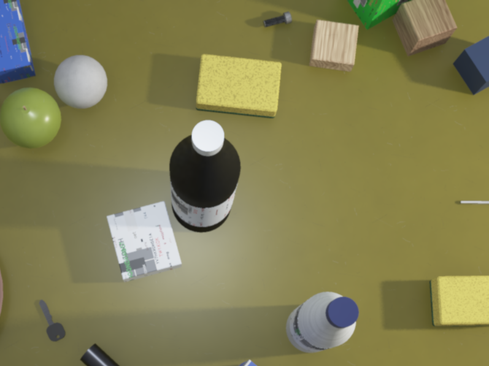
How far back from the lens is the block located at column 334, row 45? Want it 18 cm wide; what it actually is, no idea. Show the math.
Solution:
Actual size ≈ 5.6 cm
Edges: (312, 42), (355, 48)
Apparent size = √((355 − 312)² + (48 − 42)²) = 43 px
Focal length ≈ 880 px
Distance from the camera = focal length × actual size / apparent size = 880 × 5.6 / 43 = 114.6 cm
